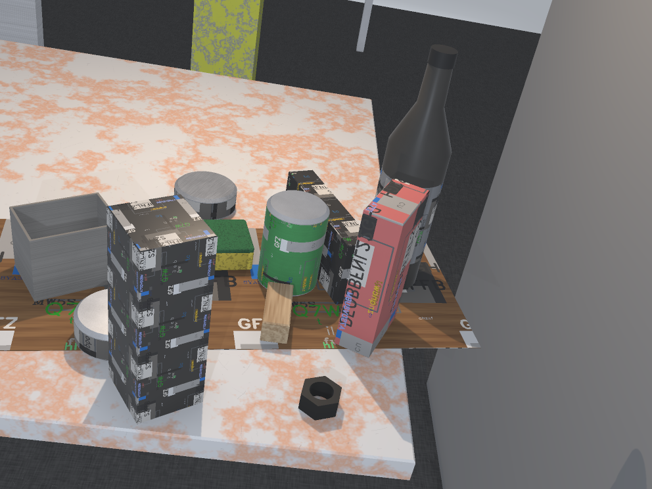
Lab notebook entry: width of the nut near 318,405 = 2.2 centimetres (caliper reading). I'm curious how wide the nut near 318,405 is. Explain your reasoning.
True span ≈ 2.2 cm (your figure)
So the width is 2.2 cm.
